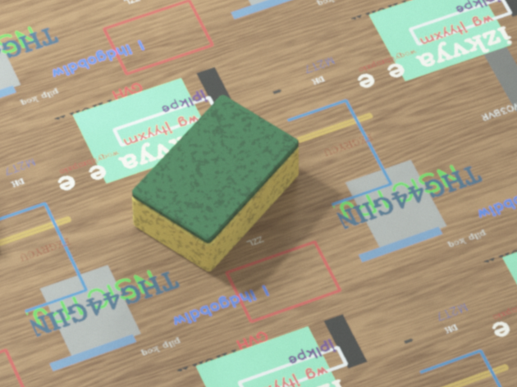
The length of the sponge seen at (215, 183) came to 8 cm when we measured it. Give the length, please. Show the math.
True span ≈ 8.0 cm, as given
Answer: 8.0 cm
